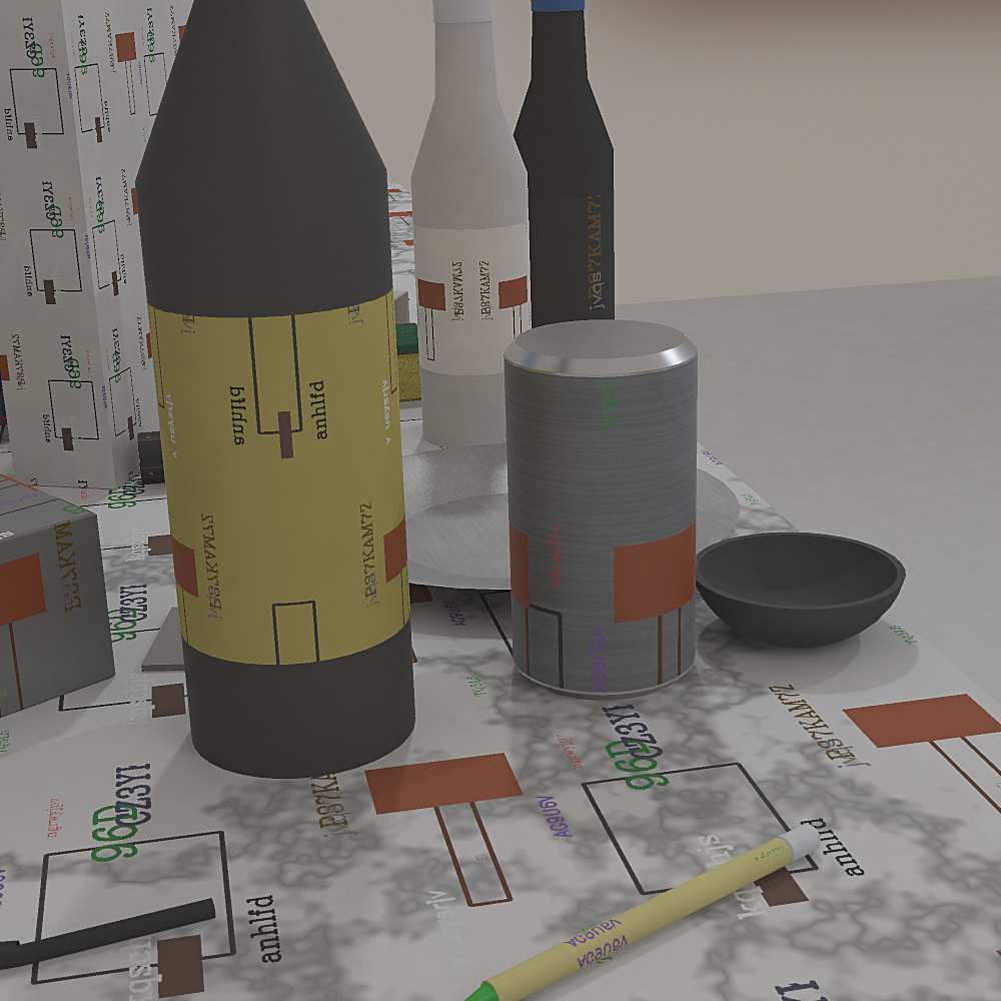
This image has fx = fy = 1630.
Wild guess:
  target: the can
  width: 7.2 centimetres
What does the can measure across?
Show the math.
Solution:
Distance ≈ 56.1 cm
Edge pixels: (509, 510), (696, 510)
Size in the image = 696 - 509 = 187 px
True size = distance * size in the image / focal length = 56.1 * 187 / 1630 = 6.4 cm
